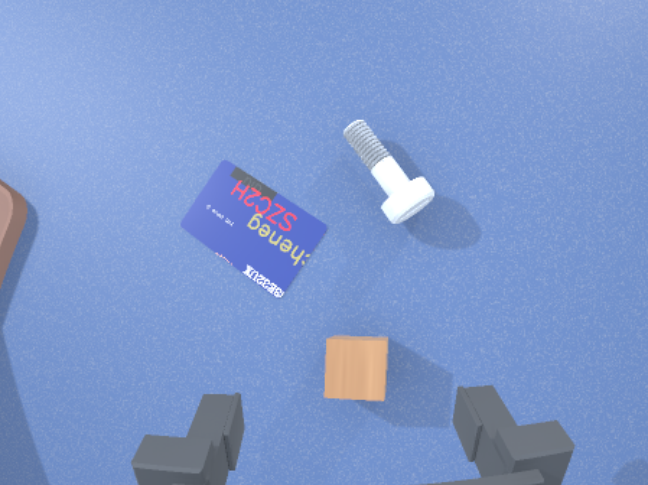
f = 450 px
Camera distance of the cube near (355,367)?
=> 22.9 cm
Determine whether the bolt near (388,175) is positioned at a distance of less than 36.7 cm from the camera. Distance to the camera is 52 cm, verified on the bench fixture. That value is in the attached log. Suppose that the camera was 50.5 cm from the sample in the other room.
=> no
